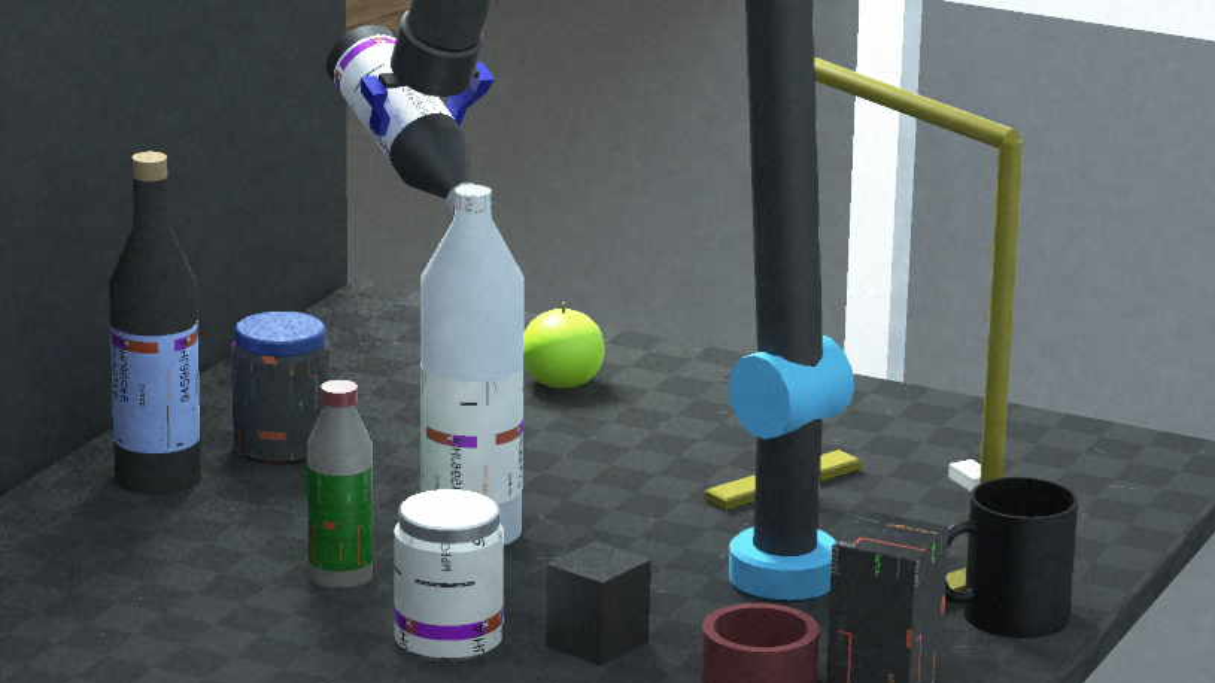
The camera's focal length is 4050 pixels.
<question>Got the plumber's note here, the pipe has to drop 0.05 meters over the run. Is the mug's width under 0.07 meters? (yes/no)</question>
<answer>no</answer>
